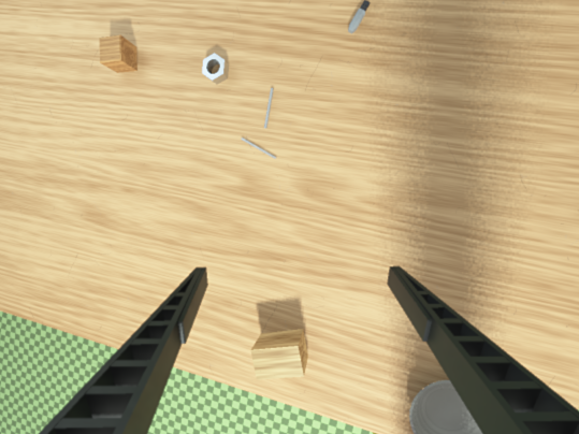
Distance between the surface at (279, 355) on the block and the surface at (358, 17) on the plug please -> 445 mm.
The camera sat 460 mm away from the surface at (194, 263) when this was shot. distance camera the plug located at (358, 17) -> 385 mm.
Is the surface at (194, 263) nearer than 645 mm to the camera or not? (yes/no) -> Yes.
